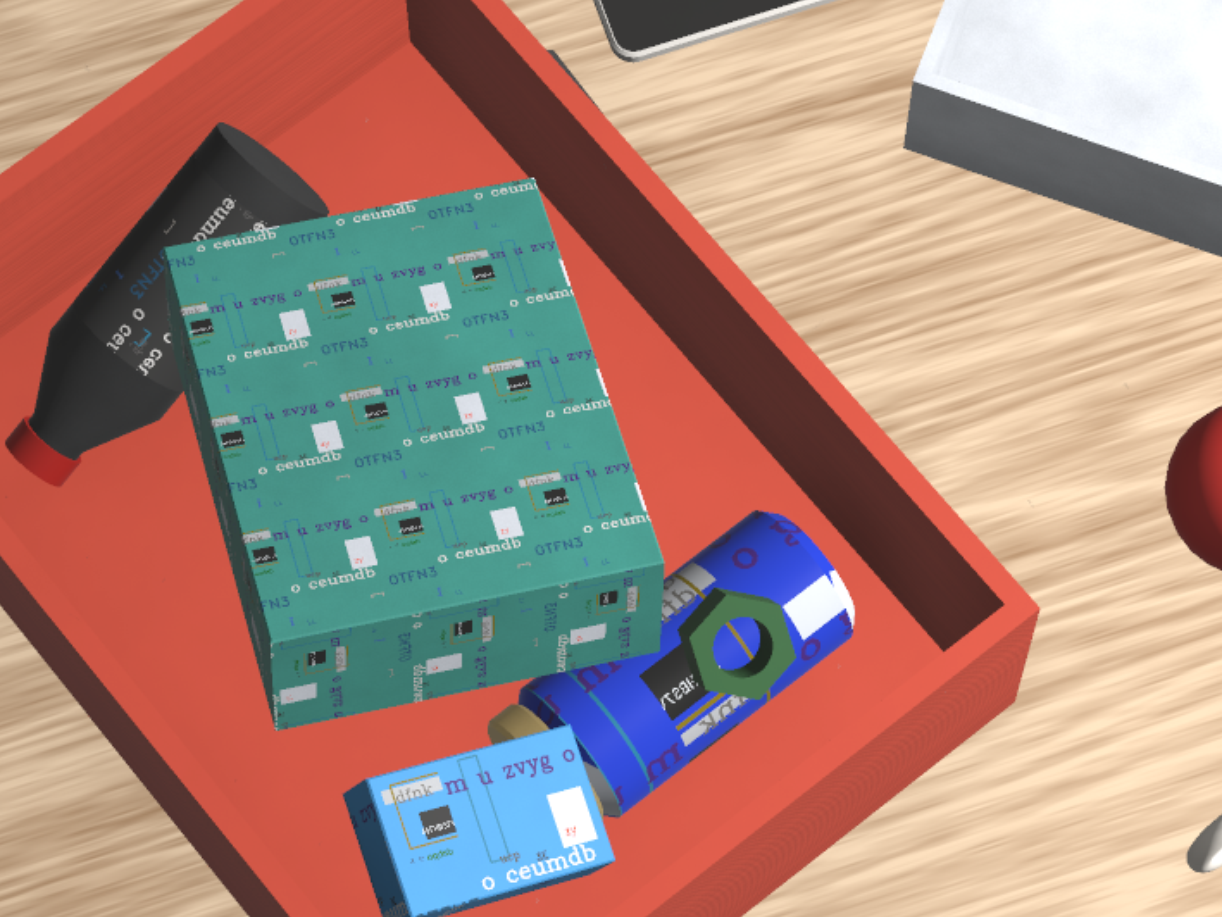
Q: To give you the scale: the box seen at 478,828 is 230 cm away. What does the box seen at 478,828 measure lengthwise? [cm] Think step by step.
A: Depth ≈ 230.0 cm (your figure)
Edge pixels: (365, 859), (592, 794)
Apparent span = √((592 - 365)² + (859 - 794)²) = 236 px
Focal length ≈ 4570 px
Physical span = depth × apparent span / focal length = 230.0 × 236 / 4570 = 11.9 cm
